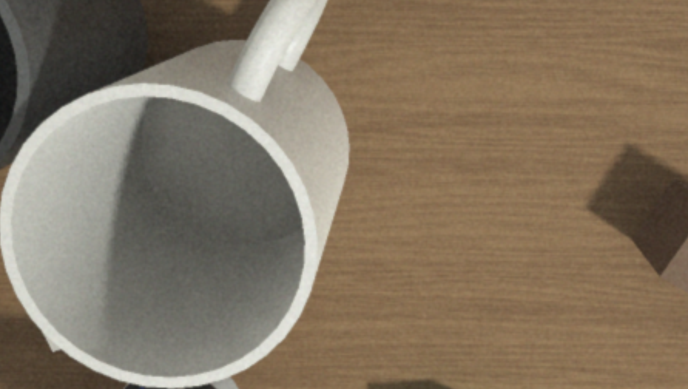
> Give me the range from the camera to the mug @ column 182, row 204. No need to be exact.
33 centimetres.
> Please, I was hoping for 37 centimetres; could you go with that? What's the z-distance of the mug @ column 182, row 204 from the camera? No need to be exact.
33 centimetres.
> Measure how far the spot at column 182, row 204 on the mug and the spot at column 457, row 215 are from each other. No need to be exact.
10 centimetres.
